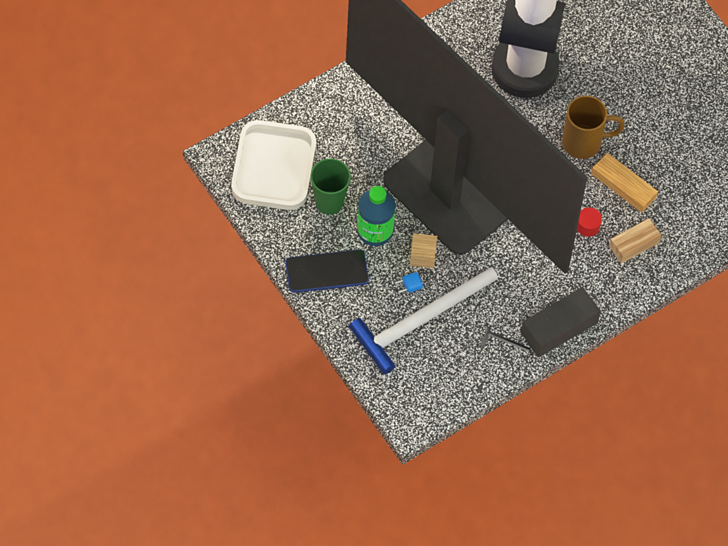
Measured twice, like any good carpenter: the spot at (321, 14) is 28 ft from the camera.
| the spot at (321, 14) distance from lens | 28 ft |
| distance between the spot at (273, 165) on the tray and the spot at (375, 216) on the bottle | 1 ft |
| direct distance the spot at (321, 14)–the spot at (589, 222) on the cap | 6 ft |
